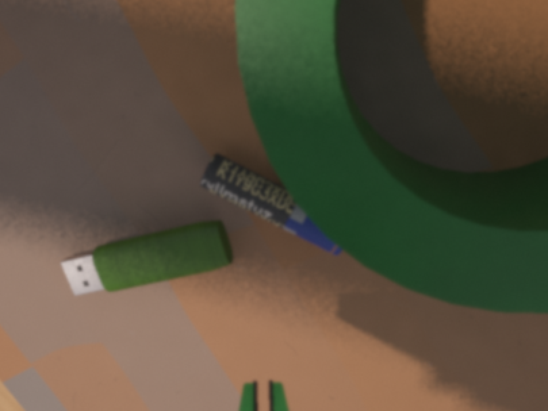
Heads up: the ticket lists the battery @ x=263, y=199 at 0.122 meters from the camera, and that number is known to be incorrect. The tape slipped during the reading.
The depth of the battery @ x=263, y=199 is 0.15 meters.
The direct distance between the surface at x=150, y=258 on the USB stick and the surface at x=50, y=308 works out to 0.049 meters.
